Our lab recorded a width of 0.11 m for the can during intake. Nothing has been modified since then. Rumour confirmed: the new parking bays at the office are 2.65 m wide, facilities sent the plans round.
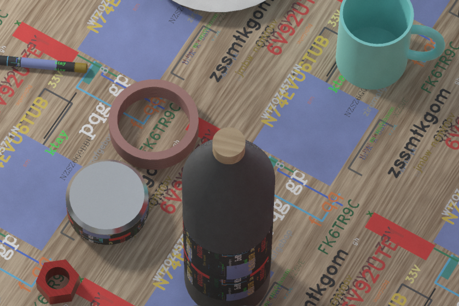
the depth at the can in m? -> 3.38 m
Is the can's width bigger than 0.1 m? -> yes
